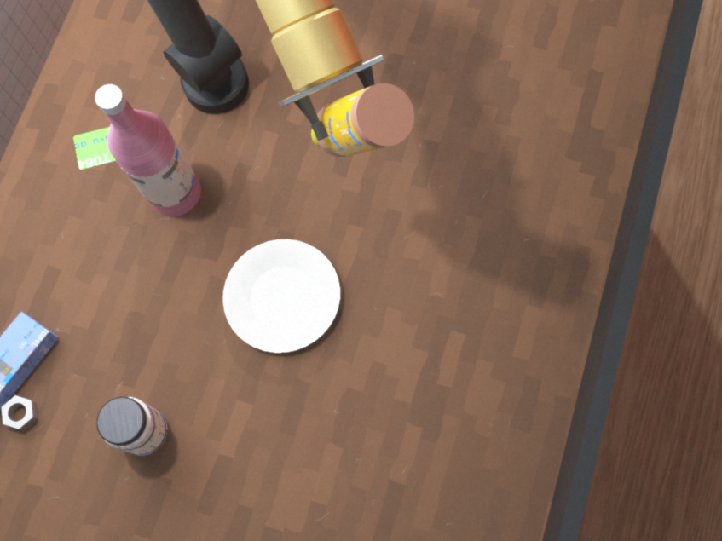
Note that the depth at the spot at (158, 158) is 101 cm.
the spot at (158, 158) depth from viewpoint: 101 cm.
